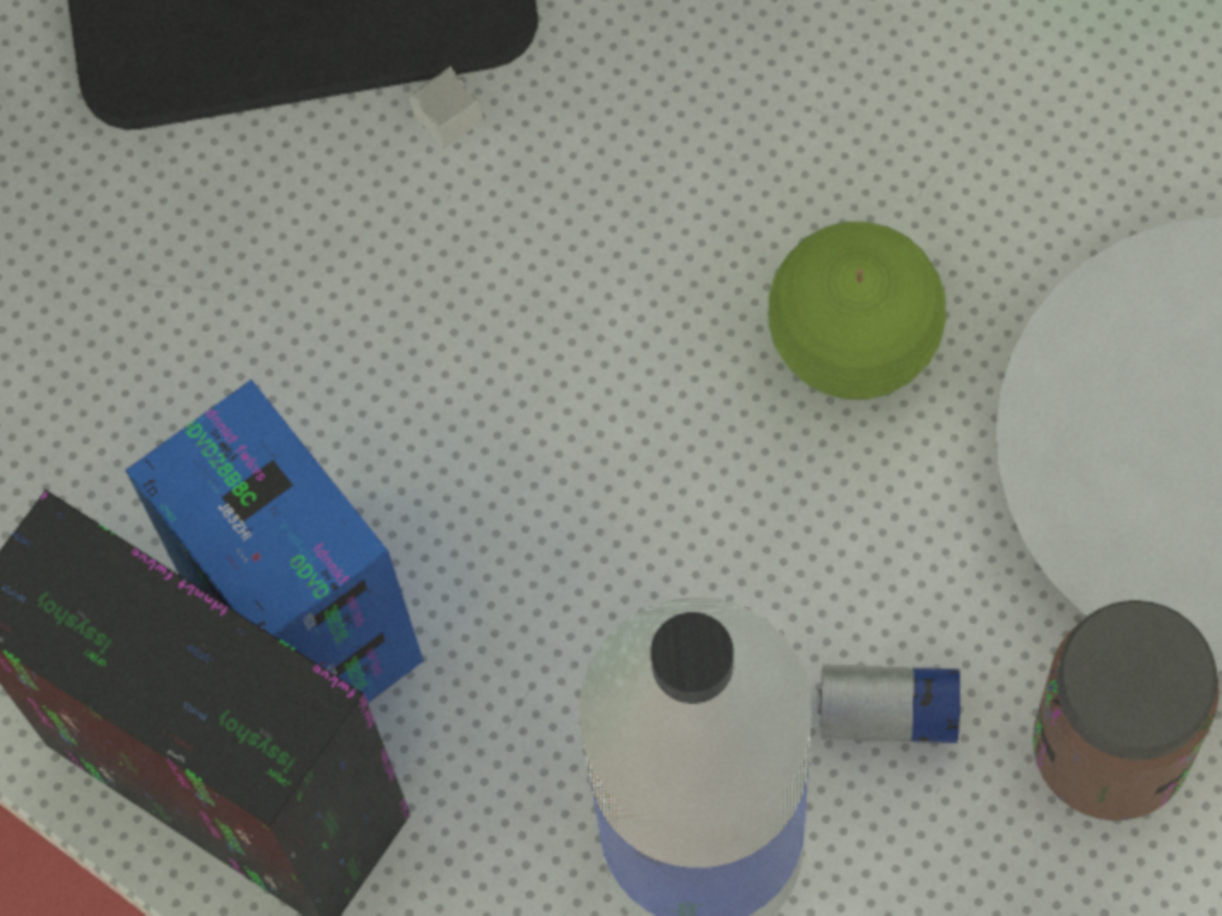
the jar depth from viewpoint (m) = 1.5
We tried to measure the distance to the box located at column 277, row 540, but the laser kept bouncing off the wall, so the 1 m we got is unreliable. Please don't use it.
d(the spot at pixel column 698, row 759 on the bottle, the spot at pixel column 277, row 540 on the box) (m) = 0.2
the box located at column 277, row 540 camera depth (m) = 1.4
